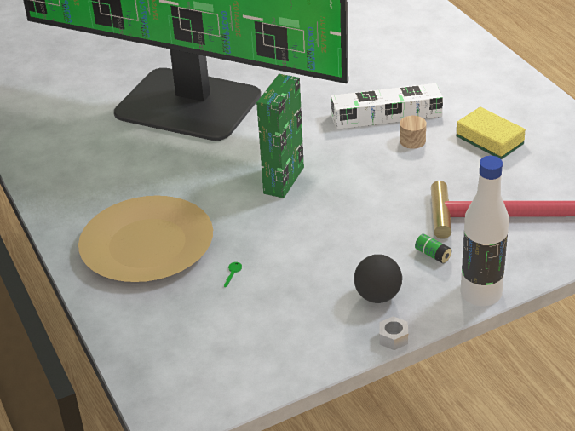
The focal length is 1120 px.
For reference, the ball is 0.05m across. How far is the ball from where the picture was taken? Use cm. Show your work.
Actual size = 5.0 cm (given)
Opposite edges: (353, 278), (401, 278)
Size in the image = 401 - 353 = 48 px
Distance from the camera = focal length * actual size / size in the image = 1120 * 5.0 / 48 = 116.7 cm
